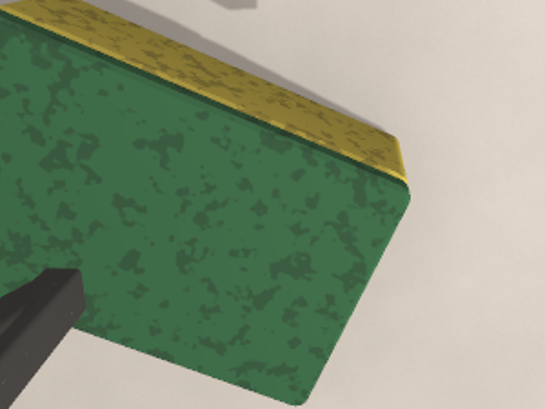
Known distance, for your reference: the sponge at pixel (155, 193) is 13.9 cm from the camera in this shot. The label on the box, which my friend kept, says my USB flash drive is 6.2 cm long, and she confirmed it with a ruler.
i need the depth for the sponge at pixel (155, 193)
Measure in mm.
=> 139 mm.
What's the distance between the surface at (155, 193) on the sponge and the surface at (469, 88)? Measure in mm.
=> 81 mm.
